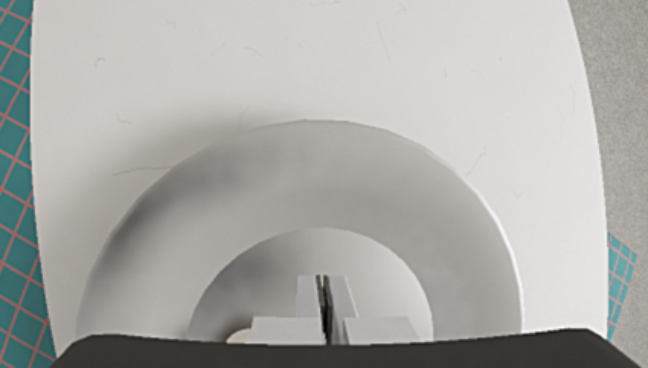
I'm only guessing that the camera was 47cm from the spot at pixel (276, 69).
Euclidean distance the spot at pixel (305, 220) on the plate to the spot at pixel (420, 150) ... 6.6cm.
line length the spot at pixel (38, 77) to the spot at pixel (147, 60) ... 5.8cm.
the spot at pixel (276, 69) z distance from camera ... 22cm.
